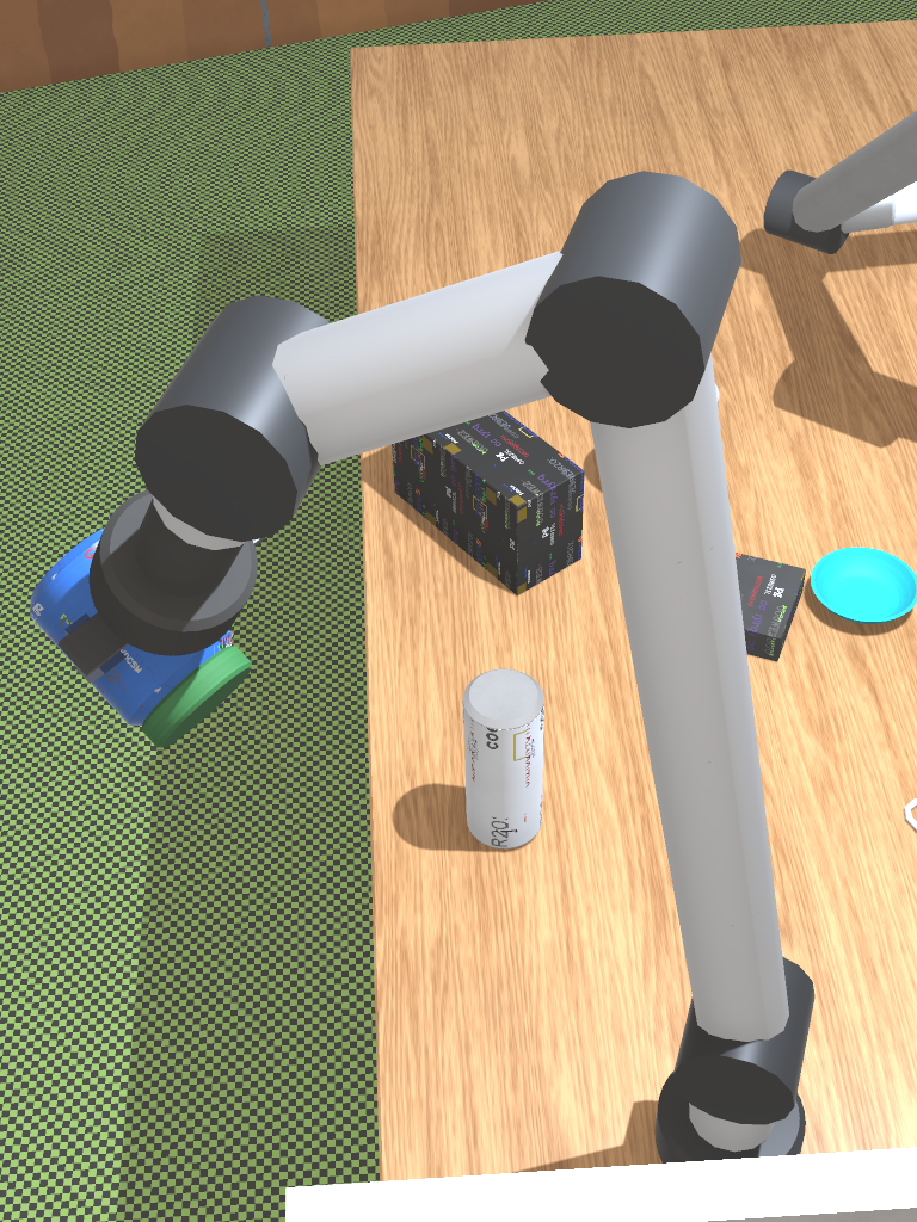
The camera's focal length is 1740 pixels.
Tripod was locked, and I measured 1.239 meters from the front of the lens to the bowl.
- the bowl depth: 1.239 meters
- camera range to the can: 1.019 meters
